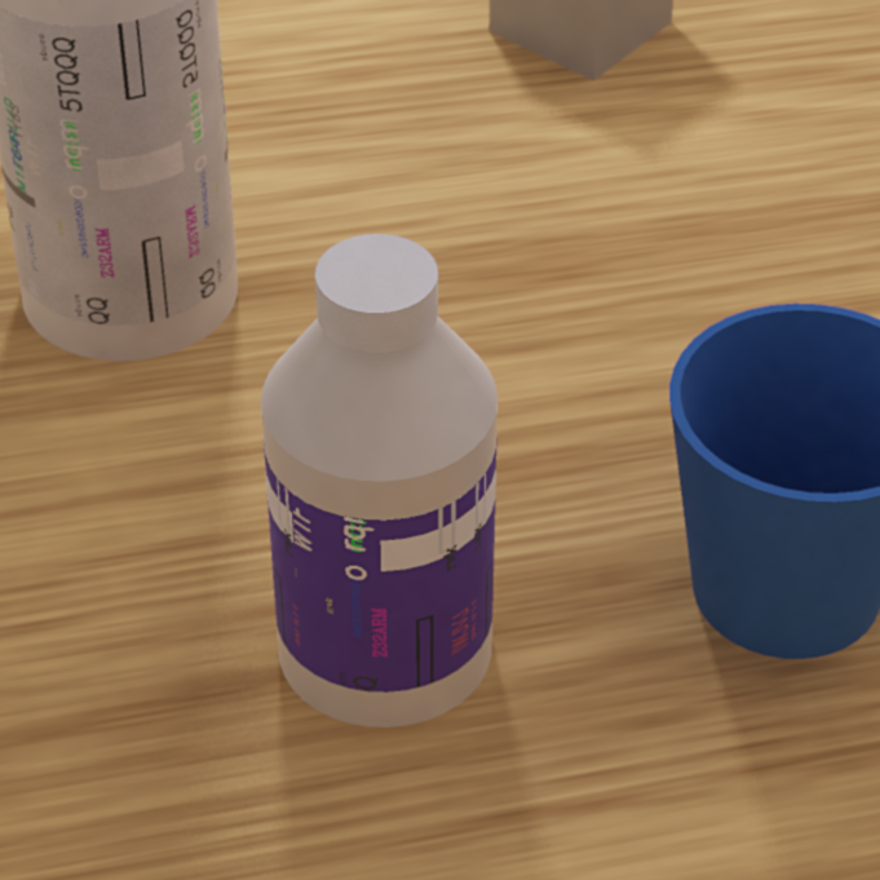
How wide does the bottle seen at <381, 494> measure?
2.3 inches
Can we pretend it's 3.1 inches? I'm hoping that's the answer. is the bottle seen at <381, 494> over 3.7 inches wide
no
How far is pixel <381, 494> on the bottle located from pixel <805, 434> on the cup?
6.2 inches
